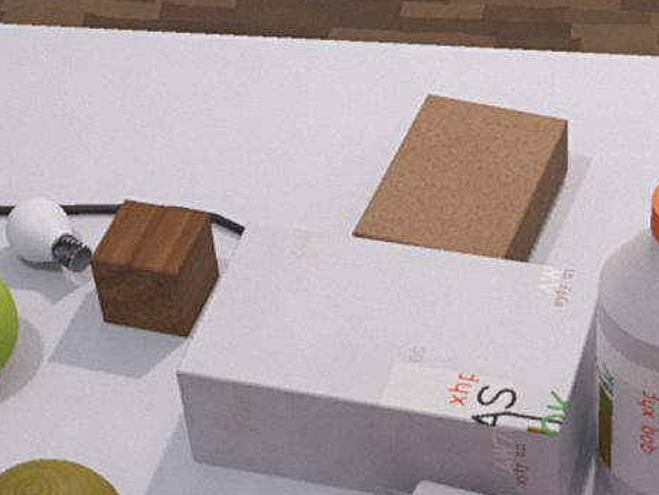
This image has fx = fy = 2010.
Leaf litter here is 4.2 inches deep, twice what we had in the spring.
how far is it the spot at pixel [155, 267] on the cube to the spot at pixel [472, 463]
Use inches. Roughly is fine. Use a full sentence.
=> The distance from the spot at pixel [155, 267] on the cube to the spot at pixel [472, 463] is 7 inches.
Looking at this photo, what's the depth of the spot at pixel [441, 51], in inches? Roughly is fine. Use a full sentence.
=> The spot at pixel [441, 51] sits 41 inches from the camera.
